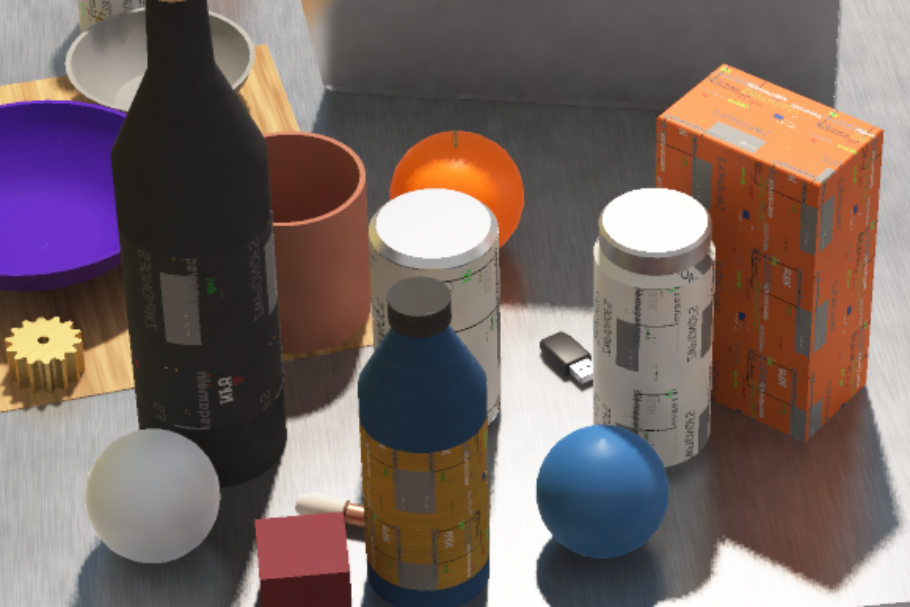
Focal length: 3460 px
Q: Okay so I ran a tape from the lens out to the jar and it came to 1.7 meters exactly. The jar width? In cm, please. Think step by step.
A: Distance ≈ 170.0 cm, as given
Edge pixels: (593, 327), (713, 327)
Span in pixels = 713 - 593 = 120 px
Physical span = distance · span in pixels / focal length = 170.0 · 120 / 3460 = 5.9 cm
